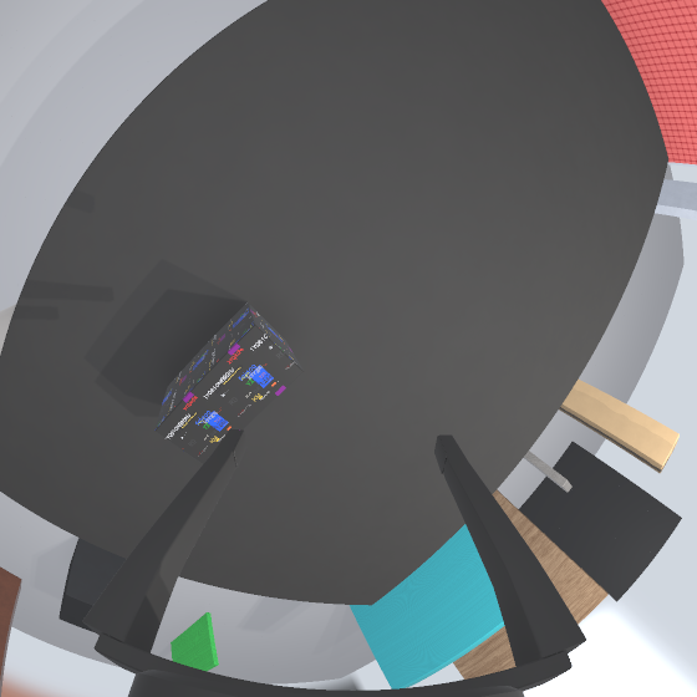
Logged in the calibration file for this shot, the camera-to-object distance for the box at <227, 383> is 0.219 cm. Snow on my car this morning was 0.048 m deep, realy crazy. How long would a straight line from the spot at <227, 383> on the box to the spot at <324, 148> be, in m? 0.223 m.
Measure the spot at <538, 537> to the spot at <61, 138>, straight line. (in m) 2.581 m.
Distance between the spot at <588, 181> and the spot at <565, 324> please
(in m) 0.261 m.
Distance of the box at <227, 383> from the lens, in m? About 0.219 m, going by the photo. Is 0.219 cm a typo?
